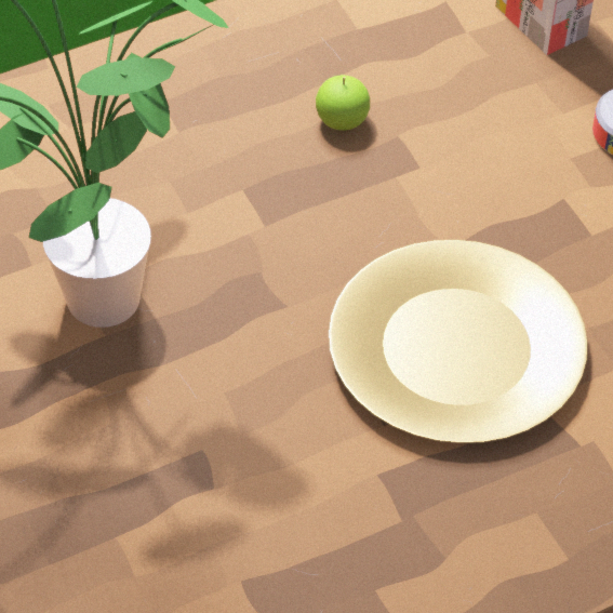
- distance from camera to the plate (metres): 1.95
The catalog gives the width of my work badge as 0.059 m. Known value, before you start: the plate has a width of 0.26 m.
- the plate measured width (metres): 0.26
